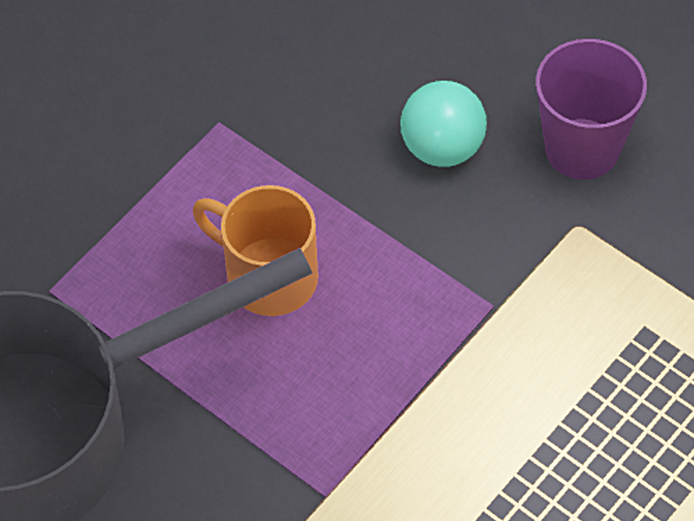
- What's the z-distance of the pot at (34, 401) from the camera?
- 1.66 metres
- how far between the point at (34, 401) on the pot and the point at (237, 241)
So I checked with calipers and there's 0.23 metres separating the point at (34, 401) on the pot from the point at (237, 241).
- 0.23 metres
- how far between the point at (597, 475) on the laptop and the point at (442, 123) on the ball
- 0.35 metres
